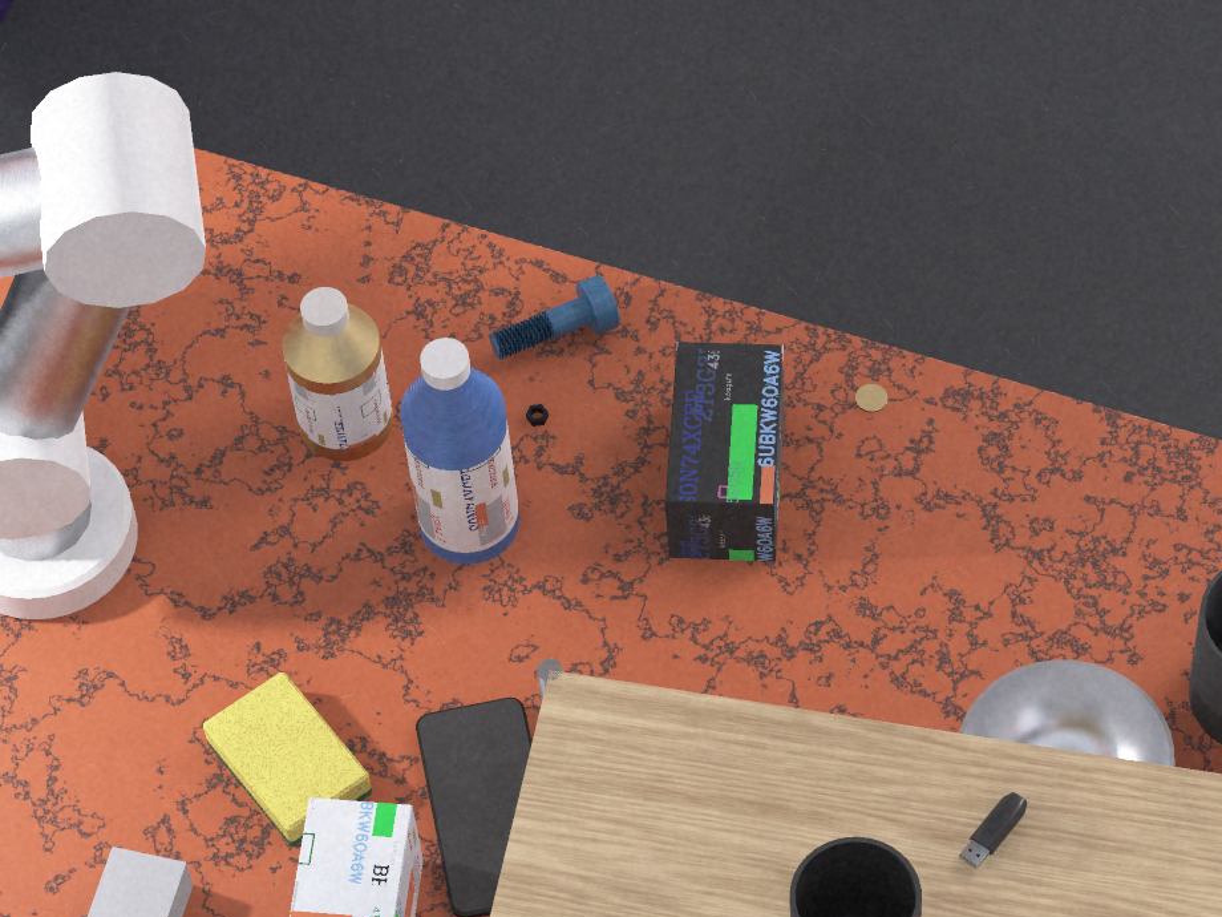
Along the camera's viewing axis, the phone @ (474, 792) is 254 cm out.
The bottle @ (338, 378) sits 260 cm from the camera.
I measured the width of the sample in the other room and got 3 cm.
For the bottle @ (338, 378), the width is 6 cm.
